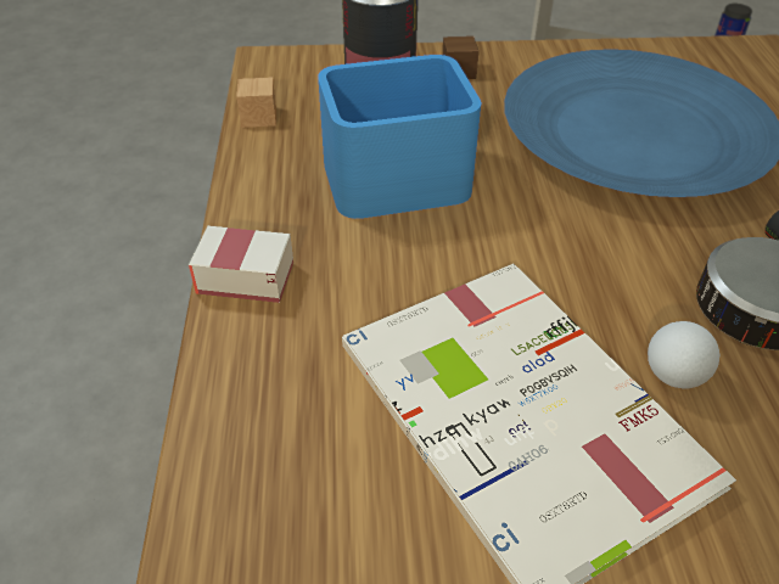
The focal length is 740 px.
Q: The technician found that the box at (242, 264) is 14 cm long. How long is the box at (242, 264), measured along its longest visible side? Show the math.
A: True size: about 14.0 cm, as given
There's nothing to calculate: the length is 14.0 cm.
